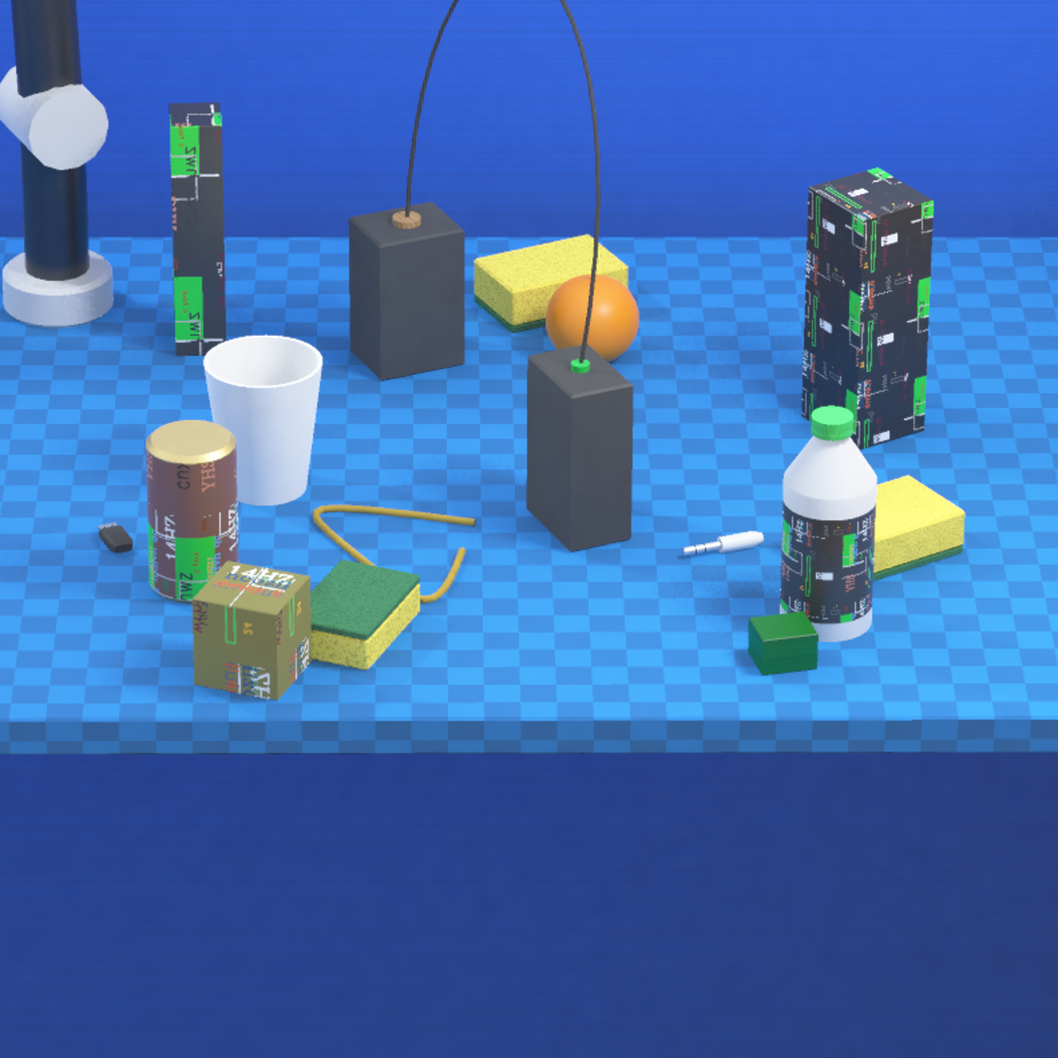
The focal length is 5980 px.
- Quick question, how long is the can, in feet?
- 0.4 feet.
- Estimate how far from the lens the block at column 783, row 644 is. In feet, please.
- 14.1 feet.
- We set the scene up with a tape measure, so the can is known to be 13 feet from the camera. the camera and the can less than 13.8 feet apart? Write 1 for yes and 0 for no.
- 1
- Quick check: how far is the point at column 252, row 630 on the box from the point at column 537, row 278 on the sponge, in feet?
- 1.9 feet.
